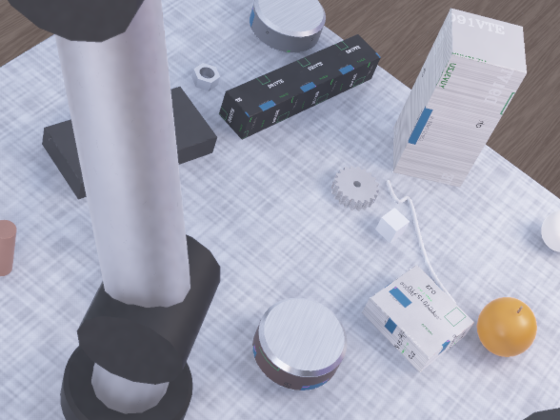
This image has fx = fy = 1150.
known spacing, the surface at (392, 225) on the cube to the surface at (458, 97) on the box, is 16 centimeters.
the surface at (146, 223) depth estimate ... 84.9 centimeters.
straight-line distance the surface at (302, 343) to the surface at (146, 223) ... 34.1 centimeters.
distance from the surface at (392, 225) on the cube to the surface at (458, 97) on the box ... 16 centimeters.
